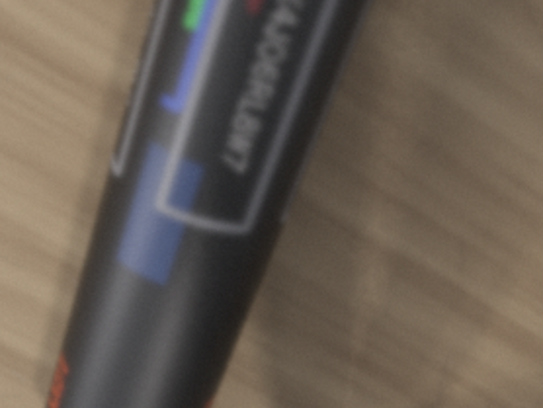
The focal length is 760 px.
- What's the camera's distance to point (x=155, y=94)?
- The depth is 6.5 cm.
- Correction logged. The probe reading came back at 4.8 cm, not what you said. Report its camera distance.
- From what you told me, 4.8 cm.
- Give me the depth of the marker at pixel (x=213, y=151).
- It's 4.8 cm away.
